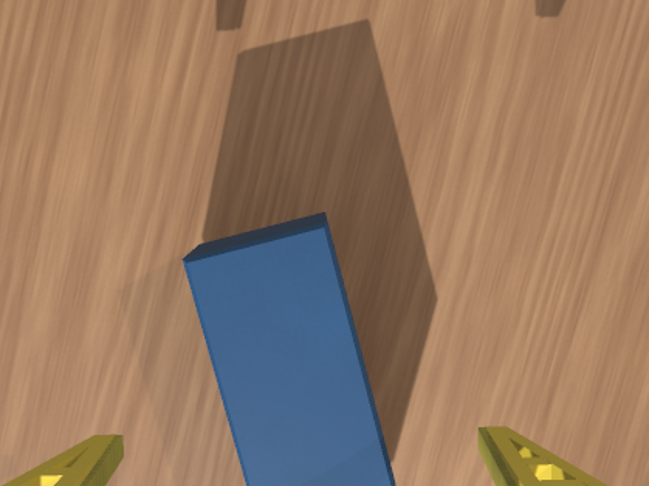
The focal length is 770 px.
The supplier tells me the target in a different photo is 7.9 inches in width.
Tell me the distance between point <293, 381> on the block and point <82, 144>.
Taking depth into account, point <293, 381> on the block and point <82, 144> are 3.4 inches apart.

